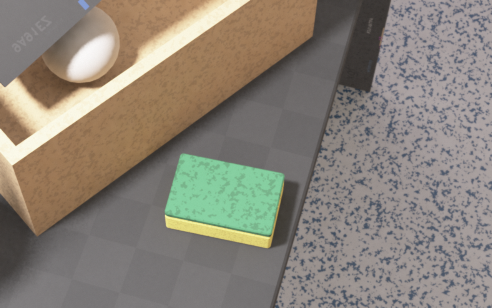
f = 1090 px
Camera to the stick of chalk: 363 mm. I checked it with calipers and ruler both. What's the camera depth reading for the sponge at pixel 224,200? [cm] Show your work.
Real size ≈ 6.1 cm
Edge pixels: (216, 237), (231, 162)
Size in pixels = √((231 - 216)² + (237 - 162)²) = 76 px
Depth = focal length · real size / size in pixels = 1090 · 6.1 / 76 = 87.5 cm
